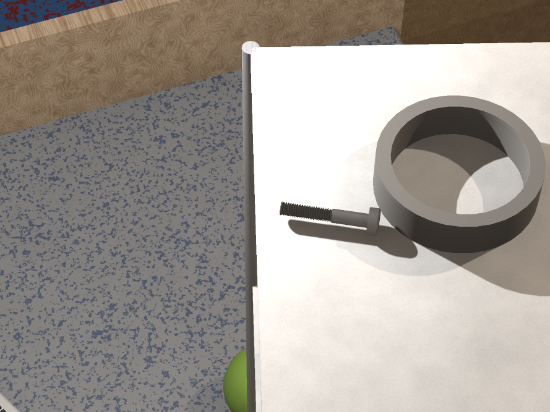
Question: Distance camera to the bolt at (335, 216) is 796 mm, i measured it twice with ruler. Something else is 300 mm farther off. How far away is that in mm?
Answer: 1096

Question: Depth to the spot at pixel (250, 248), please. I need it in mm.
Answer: 1041

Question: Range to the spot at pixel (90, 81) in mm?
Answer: 1499

